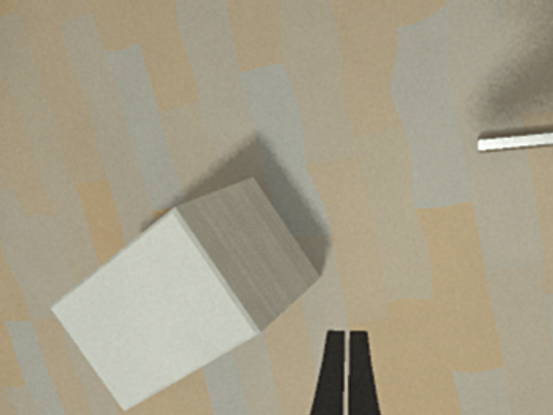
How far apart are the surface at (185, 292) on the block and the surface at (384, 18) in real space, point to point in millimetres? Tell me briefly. Estimated: 136 mm.
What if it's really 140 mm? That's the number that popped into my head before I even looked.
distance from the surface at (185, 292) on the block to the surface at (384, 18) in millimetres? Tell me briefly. ~136 mm
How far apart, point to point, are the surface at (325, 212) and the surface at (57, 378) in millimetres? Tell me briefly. Looks like 225 mm.
